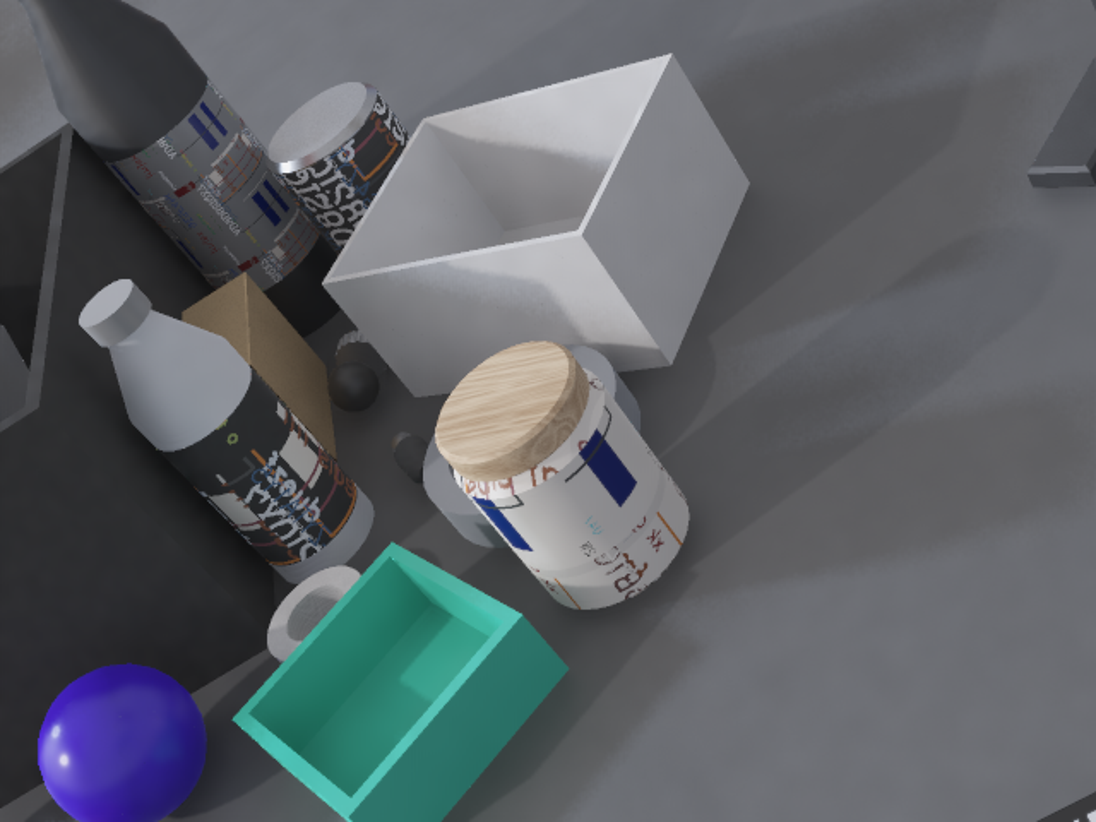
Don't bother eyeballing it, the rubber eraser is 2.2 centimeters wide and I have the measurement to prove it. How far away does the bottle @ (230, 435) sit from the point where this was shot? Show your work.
Physical size ~ 5.7 cm
Endpoints: (178, 470), (266, 384)
Size in pixels = sqrt((266 - 178)**2 + (470 - 384)**2) = 123 px
Focal length ~ 1680 px
Distance from the camera = focal length * physical size / size in pixels = 1680 * 5.7 / 123 = 77.9 cm
